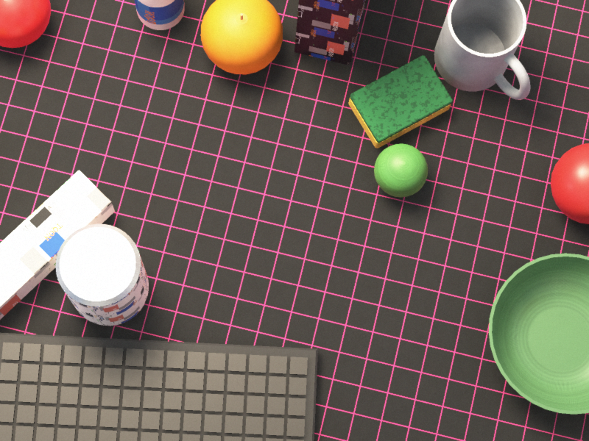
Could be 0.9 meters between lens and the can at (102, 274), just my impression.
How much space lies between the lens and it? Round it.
Approximately 1.2 meters.

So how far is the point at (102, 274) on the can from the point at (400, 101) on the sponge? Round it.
Approximately 0.3 meters.

